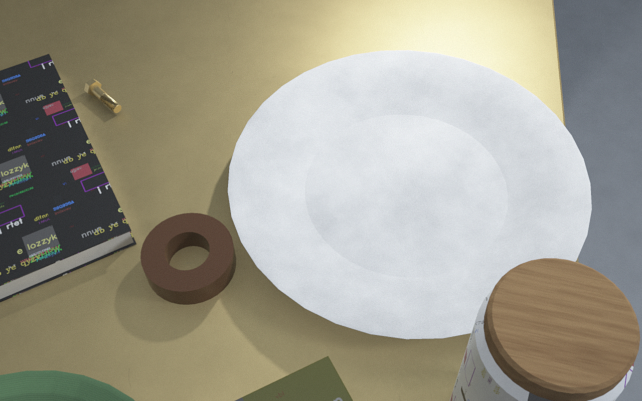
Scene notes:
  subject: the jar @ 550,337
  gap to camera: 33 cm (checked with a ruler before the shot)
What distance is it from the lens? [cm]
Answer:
33 cm
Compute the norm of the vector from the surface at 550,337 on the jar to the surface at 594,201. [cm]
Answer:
~119.9 cm
